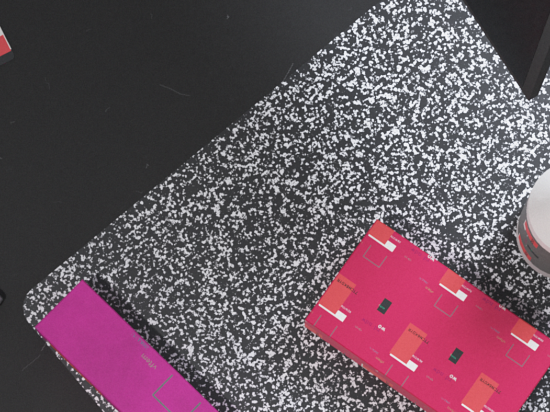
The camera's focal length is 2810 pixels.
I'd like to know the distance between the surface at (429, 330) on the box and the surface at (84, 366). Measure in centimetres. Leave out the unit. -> 25
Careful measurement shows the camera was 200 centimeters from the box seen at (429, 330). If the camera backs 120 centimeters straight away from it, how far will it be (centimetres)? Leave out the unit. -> 320
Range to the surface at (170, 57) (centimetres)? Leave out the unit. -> 207
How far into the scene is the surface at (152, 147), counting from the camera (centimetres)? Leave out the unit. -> 206
